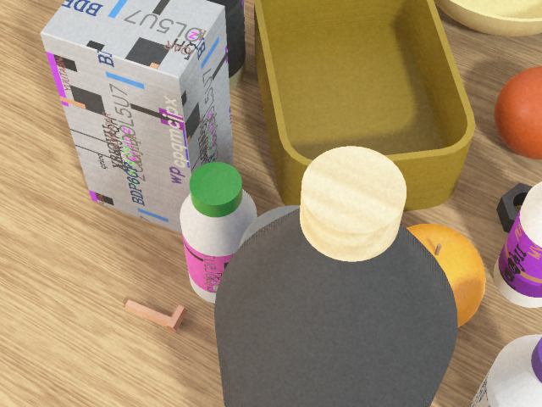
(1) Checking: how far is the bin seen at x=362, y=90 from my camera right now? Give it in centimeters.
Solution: about 66.7 cm
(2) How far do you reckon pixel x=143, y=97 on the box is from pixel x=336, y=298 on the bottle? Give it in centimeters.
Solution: about 25.5 cm
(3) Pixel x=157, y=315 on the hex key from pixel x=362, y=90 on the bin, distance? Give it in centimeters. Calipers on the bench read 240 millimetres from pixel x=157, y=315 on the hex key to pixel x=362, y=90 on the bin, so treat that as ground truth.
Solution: 24 cm
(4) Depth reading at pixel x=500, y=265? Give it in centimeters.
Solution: about 55.9 cm
